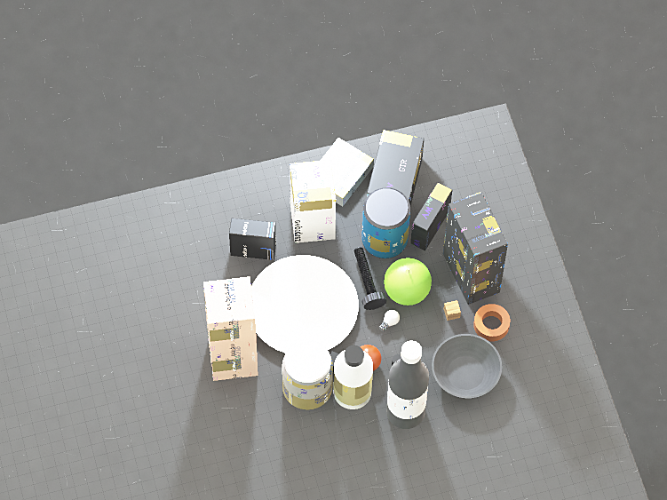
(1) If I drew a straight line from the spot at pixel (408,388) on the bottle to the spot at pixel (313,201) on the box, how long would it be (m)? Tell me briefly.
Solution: It's about 0.35 meters.
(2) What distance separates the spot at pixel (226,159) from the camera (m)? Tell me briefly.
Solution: Its depth is about 4.8 meters.
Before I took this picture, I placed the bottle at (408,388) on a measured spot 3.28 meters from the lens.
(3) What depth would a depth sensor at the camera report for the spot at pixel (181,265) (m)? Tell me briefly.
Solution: That's 3.52 meters.
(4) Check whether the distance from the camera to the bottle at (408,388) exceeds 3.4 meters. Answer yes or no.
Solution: No.
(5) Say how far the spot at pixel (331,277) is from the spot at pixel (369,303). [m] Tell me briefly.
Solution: I get 0.08 meters.
